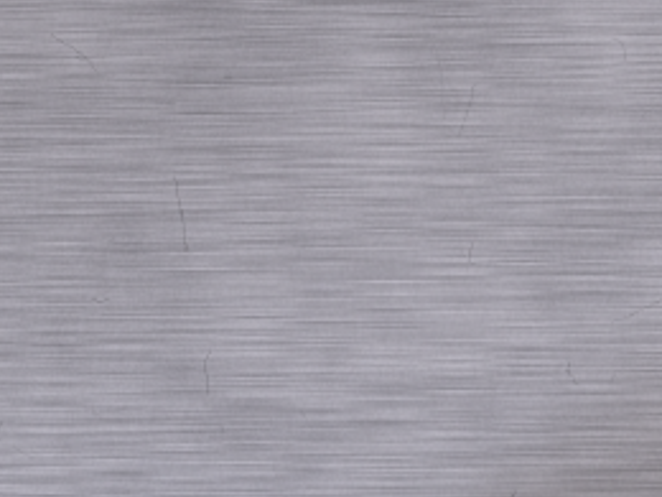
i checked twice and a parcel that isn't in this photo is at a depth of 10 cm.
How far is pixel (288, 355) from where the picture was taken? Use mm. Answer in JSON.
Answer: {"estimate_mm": 367}
